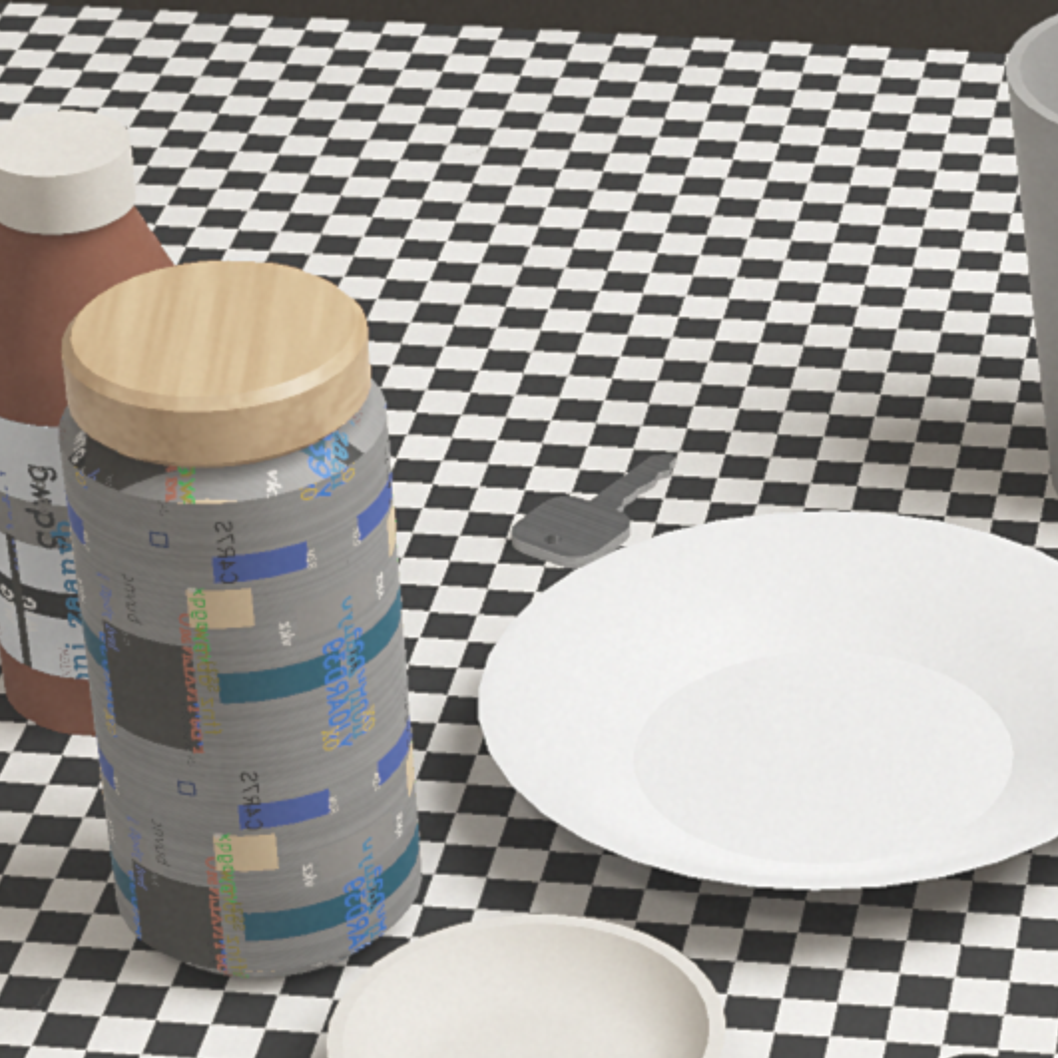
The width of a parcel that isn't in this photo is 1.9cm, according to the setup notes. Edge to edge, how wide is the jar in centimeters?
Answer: The span of the jar from edge to edge is 6.1cm.
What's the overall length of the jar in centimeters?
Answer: The longest visible dimension of the jar is 14.1cm.
